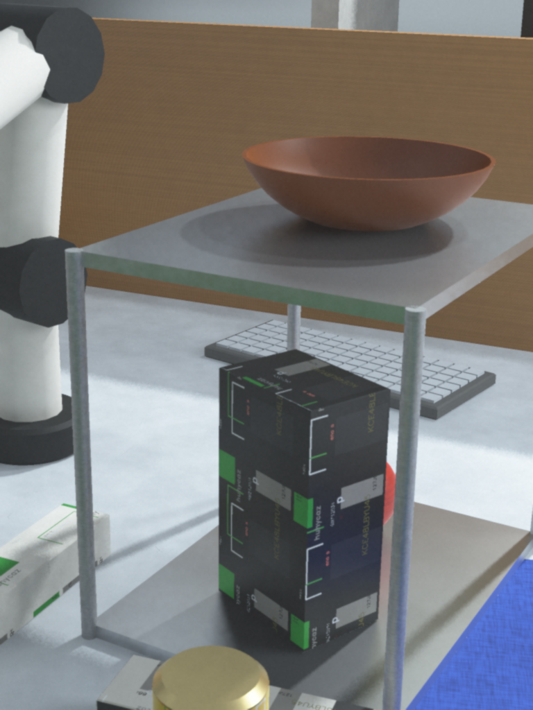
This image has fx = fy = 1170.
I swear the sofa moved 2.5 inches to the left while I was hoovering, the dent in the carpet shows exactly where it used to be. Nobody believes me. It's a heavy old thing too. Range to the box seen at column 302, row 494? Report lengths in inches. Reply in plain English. Roughly 28.7 inches.
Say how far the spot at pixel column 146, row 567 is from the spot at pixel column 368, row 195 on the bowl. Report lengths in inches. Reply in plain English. Somewhere around 13.6 inches.
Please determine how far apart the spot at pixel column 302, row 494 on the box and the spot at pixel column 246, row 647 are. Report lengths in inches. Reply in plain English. My estimate is 4.6 inches.
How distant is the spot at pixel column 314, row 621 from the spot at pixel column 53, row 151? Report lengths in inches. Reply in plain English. 18.7 inches or so.
